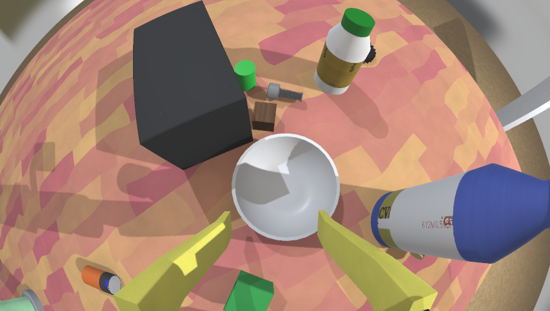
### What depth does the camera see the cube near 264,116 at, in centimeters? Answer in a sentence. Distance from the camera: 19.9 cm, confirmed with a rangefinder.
The range from the camera to the cube near 264,116 is 19.9 cm.

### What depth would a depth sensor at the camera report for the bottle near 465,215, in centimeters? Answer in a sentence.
In camera coordinates, the bottle near 465,215 has a depth of 7.7 cm.

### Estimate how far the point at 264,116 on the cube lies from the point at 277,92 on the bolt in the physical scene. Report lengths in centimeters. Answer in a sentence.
The segment joining the point at 277,92 on the bolt and the point at 264,116 on the cube has a length of 3.6 cm.

